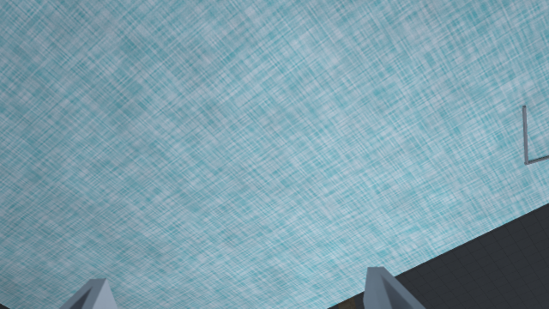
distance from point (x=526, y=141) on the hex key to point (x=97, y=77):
45 cm
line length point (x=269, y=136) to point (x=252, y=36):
11 cm
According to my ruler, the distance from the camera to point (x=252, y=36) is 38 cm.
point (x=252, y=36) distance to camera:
38 cm
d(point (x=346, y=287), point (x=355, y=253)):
7 cm
